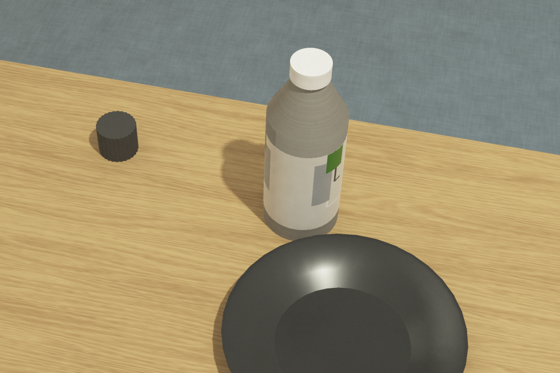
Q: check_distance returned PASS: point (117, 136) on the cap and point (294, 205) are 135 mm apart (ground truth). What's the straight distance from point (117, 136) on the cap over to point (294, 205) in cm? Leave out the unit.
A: 13.5
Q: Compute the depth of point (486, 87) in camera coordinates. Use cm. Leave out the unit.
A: 173.3
